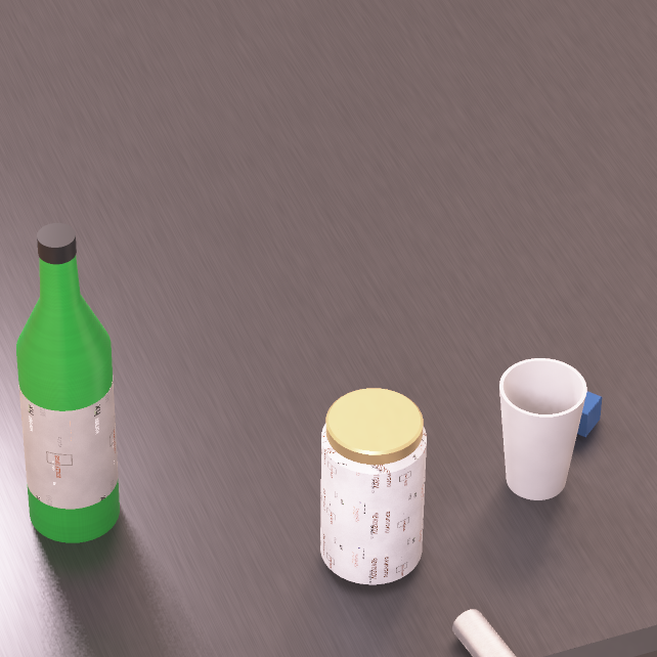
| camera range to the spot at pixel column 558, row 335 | 2.68m. |
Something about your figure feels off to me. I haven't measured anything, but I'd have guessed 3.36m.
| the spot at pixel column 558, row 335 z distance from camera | 2.68m. |
